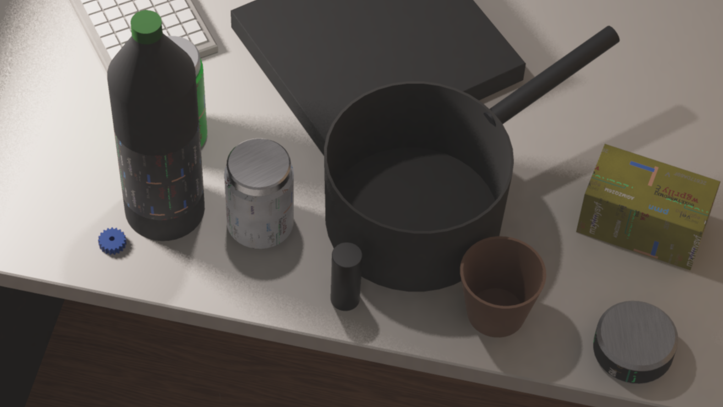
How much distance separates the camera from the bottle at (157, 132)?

That's 1.8m.

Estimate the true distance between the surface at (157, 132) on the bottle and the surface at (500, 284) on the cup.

Just about 0.4m.

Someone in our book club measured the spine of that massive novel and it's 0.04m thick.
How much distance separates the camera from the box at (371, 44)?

2.1m from the camera.

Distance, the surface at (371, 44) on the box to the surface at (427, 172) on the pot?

They're about 0.2m apart.

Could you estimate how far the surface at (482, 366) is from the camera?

The depth is 1.9m.

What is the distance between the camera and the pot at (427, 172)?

2m.

